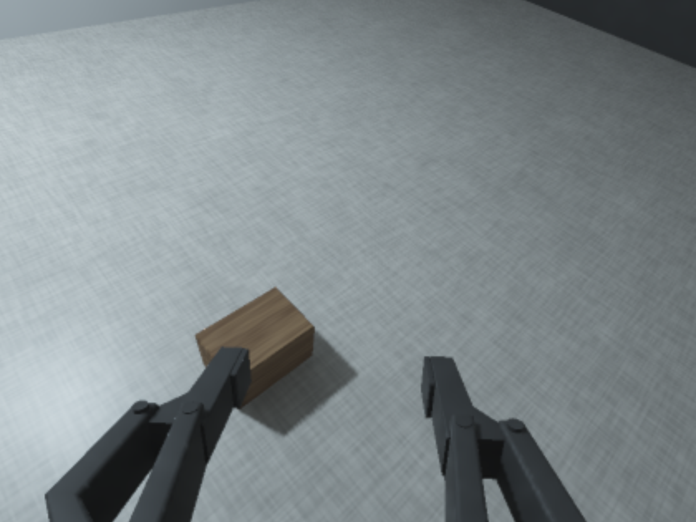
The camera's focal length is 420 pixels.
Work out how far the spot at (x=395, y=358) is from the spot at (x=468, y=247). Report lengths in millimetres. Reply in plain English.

The direct distance between the spot at (x=395, y=358) and the spot at (x=468, y=247) works out to 132 millimetres.

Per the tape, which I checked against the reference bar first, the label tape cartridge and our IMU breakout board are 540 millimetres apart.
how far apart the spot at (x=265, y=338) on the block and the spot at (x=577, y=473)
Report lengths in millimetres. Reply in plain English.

The distance from the spot at (x=265, y=338) on the block to the spot at (x=577, y=473) is 199 millimetres.

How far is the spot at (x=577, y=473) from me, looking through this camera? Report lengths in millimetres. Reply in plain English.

The z-distance from the camera to the spot at (x=577, y=473) is 245 millimetres.

